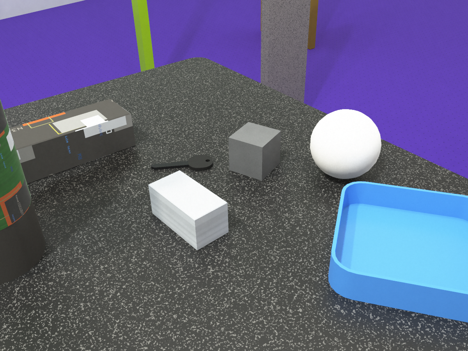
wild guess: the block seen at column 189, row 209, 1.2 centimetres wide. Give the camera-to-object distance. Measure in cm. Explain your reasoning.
Real size ~ 3.8 cm
Endpoints: (171, 228), (205, 188)
Apparent size = sqrt((205 - 171)**2 + (228 - 188)**2) = 52 px
Focal length ~ 480 px
Distance = focal length * real size / apparent size = 480 * 3.8 / 52 = 35.1 cm
